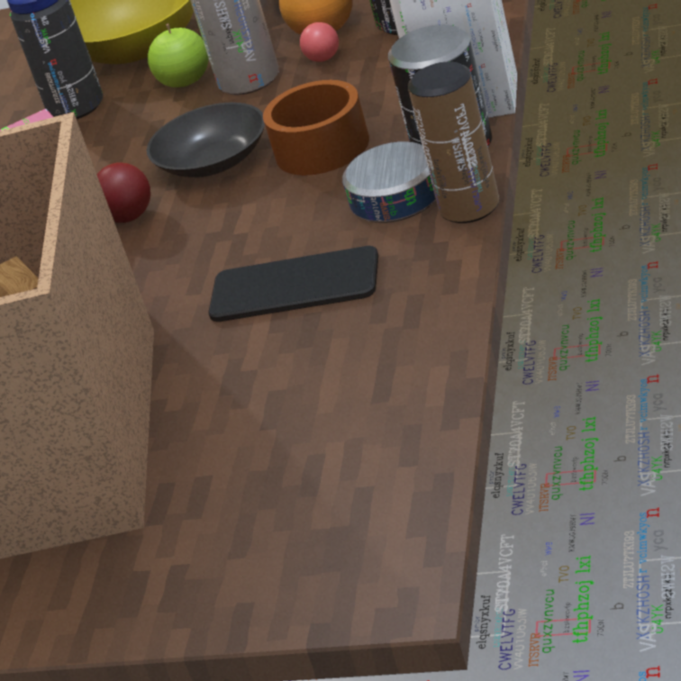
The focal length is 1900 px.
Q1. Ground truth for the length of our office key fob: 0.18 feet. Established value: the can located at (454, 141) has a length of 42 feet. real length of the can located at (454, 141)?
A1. About 0.5 feet, going by the photo. Is 42 feet a typo?

